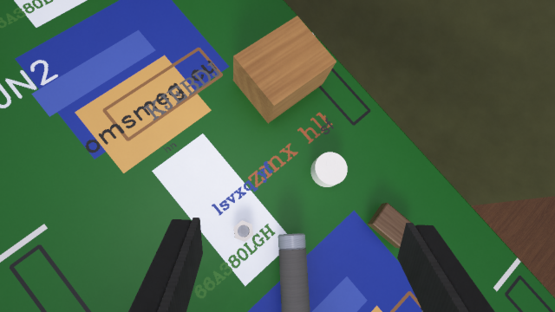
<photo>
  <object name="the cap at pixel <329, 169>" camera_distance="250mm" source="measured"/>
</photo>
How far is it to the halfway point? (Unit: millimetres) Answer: 125mm
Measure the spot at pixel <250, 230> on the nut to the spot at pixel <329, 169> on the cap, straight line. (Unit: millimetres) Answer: 76mm
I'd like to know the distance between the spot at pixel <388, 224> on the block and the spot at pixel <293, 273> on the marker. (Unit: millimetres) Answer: 85mm
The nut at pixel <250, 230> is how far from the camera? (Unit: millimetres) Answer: 238mm
